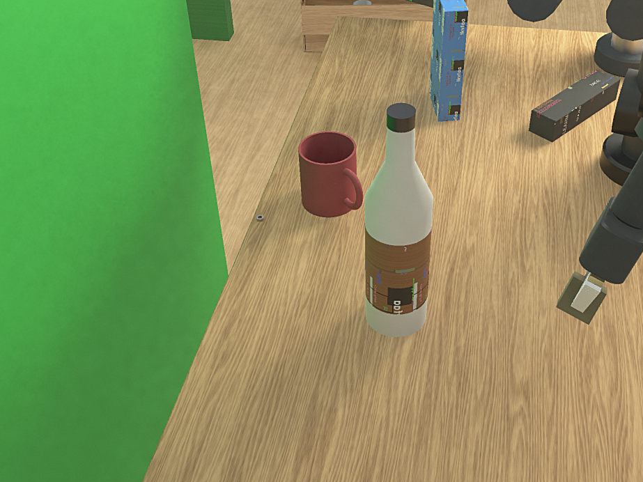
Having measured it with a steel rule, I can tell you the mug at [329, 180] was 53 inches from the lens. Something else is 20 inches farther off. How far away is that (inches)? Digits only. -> 73
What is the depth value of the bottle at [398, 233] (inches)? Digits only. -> 41.9
